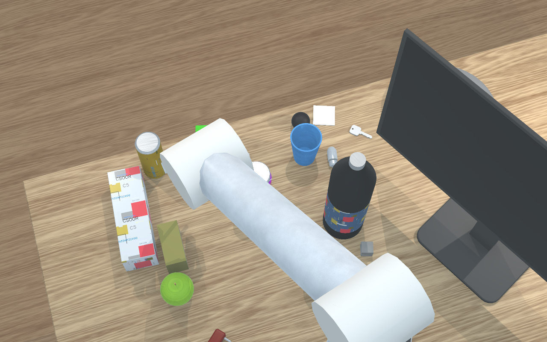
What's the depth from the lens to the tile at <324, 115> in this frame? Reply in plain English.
Looks like 183.1 centimeters.
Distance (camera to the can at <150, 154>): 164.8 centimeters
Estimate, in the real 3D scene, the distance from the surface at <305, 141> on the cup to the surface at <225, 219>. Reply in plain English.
I get 25.2 centimeters.
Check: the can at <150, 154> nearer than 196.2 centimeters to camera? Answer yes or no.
Yes.
